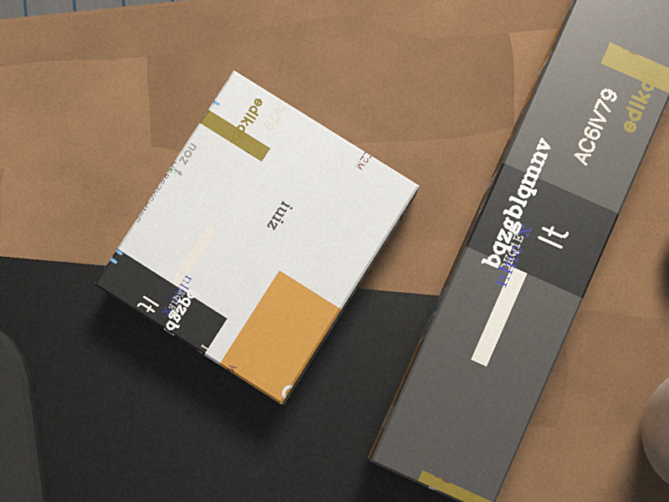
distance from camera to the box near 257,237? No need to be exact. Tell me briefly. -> Somewhere near 0.46 m.
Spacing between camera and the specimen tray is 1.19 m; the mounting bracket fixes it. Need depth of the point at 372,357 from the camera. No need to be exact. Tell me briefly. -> Looks like 0.48 m.
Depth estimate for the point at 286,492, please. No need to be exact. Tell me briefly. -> Looks like 0.47 m.
